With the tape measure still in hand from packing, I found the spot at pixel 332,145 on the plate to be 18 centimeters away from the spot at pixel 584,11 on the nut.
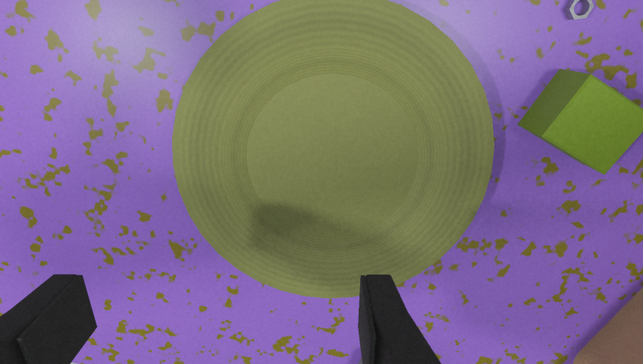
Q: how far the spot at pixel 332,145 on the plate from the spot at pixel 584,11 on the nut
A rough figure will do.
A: As the crow flies, the spot at pixel 332,145 on the plate to the spot at pixel 584,11 on the nut is 18 centimeters.
